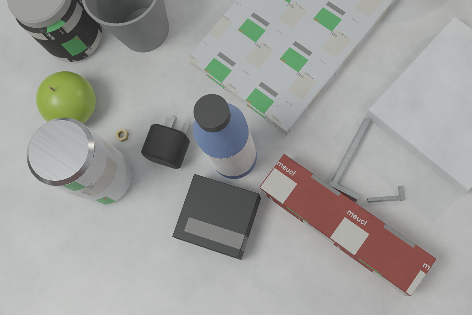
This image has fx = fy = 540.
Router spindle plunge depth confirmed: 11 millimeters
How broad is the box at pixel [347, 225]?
Measured across, the box at pixel [347, 225] comes to 46 millimeters.
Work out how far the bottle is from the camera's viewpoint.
The distance from the camera to the bottle is 467 millimeters.
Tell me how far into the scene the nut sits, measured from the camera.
The camera sees the nut at a depth of 620 millimeters.
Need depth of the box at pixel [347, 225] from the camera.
Seen from the camera, the box at pixel [347, 225] lies at a depth of 530 millimeters.
